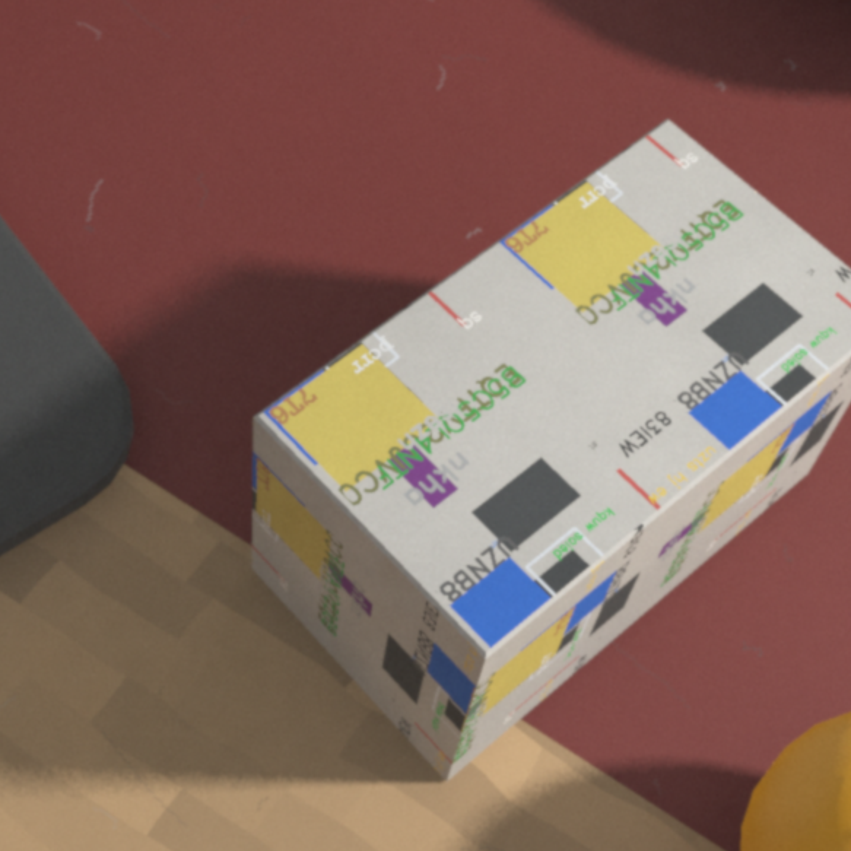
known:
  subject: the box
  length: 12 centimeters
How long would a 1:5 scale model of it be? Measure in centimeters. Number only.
2.4
